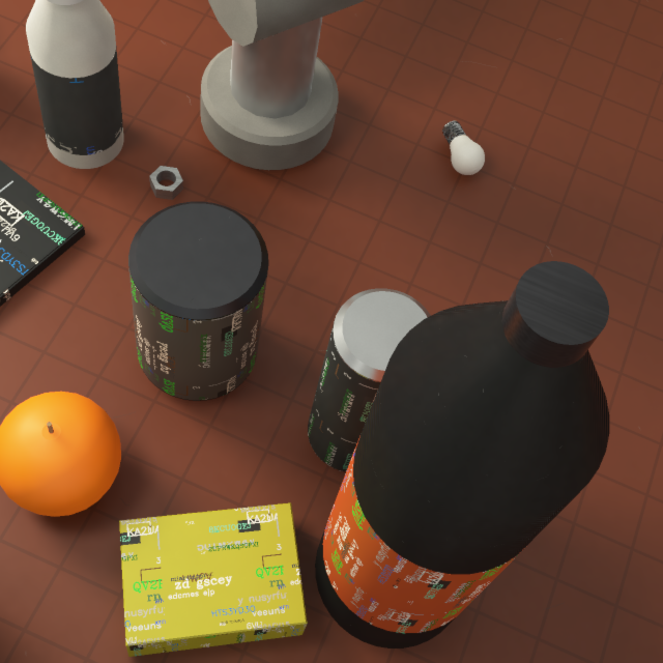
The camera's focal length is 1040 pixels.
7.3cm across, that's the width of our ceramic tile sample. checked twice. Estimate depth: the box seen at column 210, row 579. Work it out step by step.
Physical size ~ 9.3 cm
Edge pixels: (123, 588), (299, 566)
Size in the image = sqrt((299 - 123)**2 + (588 - 566)**2) = 177 px
Distance from the camera = focal length * physical size / size in the image = 1040 * 9.3 / 177 = 54.6 cm
